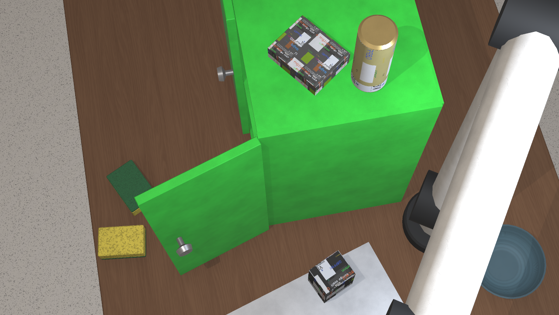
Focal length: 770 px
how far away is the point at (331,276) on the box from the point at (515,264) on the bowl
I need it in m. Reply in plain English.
Estimated: 0.37 m.
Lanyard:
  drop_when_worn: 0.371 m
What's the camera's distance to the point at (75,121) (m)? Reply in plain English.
That's 2.374 m.
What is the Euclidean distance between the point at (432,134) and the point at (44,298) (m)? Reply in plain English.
Looks like 1.225 m.
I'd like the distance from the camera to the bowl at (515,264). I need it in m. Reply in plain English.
I'd say 1.485 m.
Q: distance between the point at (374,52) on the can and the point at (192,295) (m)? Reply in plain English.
approx 0.677 m
